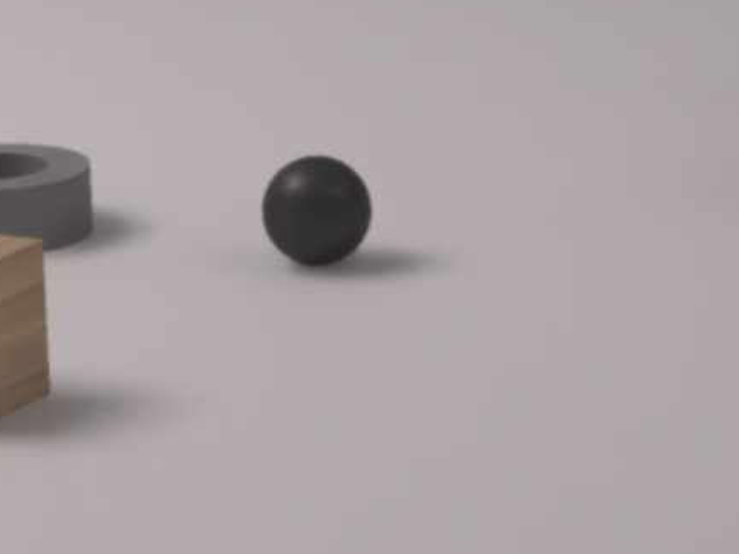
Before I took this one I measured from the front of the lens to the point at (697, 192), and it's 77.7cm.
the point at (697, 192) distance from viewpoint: 77.7cm.
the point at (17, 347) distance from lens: 63.9cm.
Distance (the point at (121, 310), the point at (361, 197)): 5.3cm.
